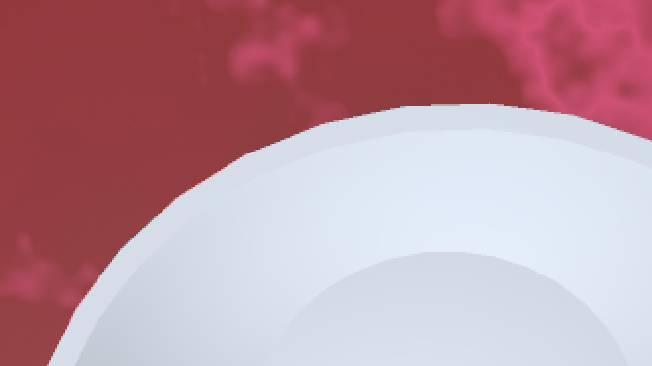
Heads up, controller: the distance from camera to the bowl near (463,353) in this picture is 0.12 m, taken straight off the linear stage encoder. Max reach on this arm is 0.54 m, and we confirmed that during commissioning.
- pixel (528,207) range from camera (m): 0.11
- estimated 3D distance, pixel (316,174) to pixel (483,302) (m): 0.03
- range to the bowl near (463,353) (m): 0.12
